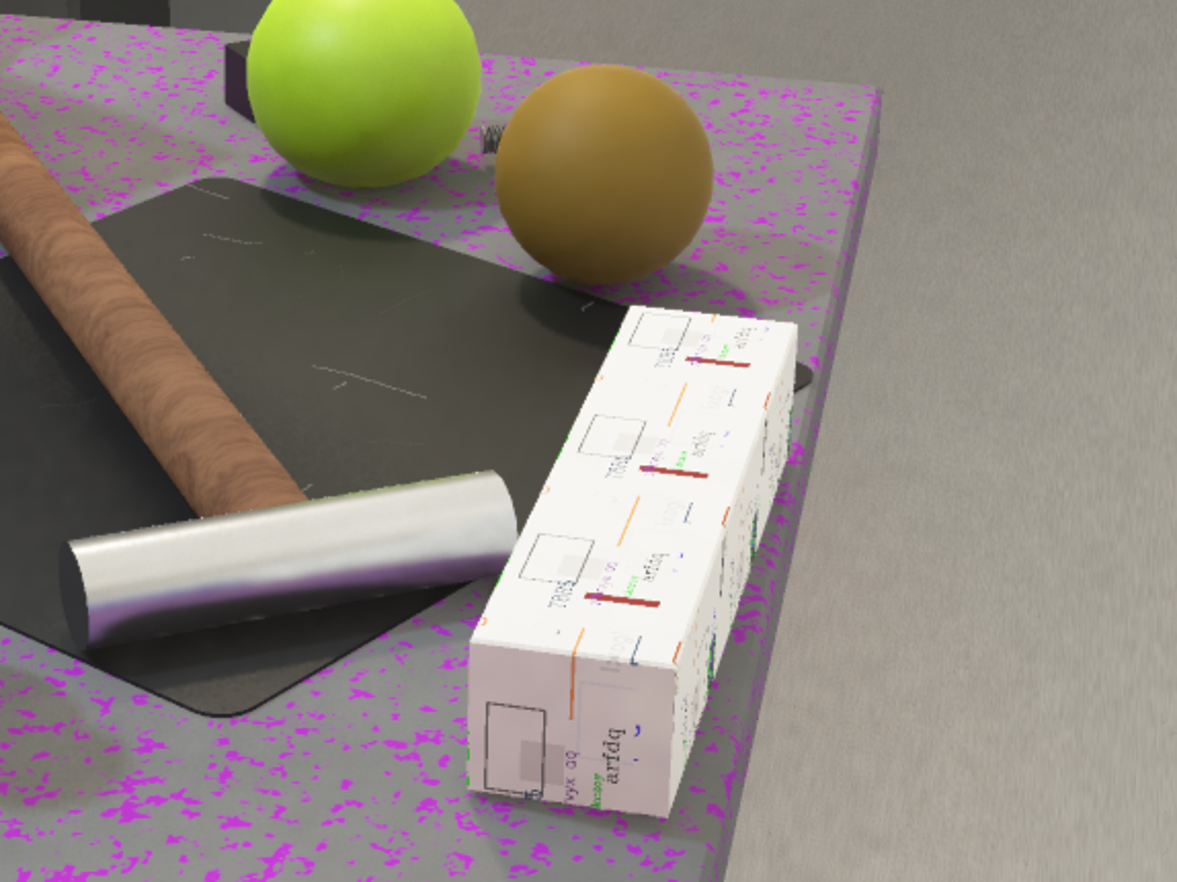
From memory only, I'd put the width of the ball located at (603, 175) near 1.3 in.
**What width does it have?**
~2.6 in.

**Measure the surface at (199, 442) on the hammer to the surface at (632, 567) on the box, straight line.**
~5.6 in.

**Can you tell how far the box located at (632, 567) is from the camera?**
~28.3 in.

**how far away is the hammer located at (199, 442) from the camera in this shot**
~31.7 in.

